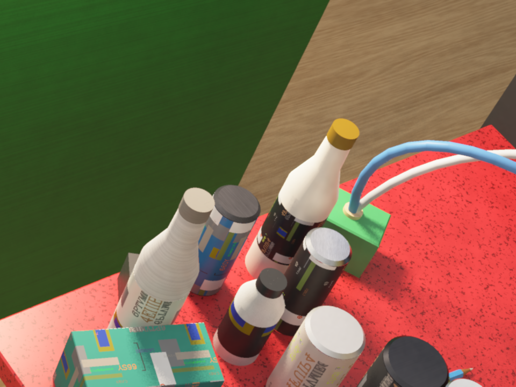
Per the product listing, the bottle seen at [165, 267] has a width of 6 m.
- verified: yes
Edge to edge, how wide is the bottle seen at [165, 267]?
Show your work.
6 m can't be right, so I'll go by the picture.
Depth ≈ 120.5 cm
Edge pixels: (140, 252), (196, 277)
Size in the image = √((196 − 140)² + (277 − 252)²) = 61 px
Focal length ≈ 1250 px
Real size = depth × size in the image ÷ focal length = 120.5 × 61 ÷ 1250 = 5.9 cm
